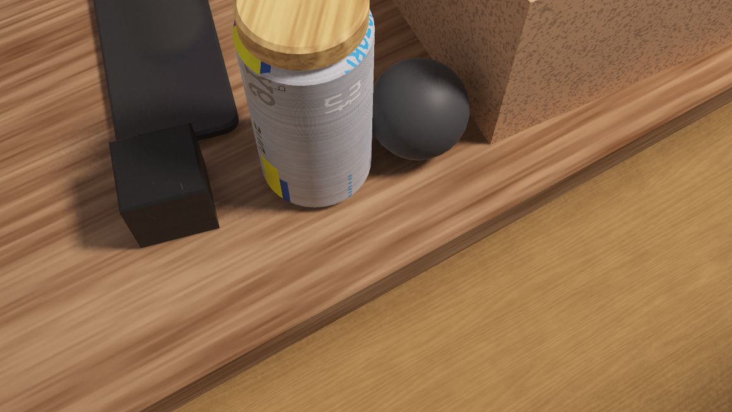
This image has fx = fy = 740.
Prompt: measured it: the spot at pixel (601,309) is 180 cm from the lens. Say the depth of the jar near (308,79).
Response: 42.2 cm

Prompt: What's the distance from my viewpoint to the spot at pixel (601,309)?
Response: 180 cm

